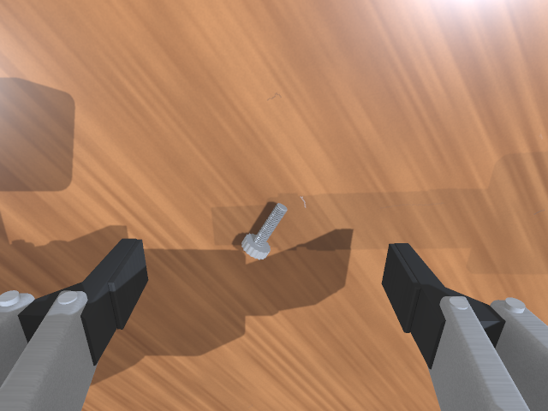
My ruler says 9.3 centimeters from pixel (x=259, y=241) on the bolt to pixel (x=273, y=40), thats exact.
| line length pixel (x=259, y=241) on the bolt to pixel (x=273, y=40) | 9.3 centimeters |
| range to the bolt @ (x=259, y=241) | 17.8 centimeters |
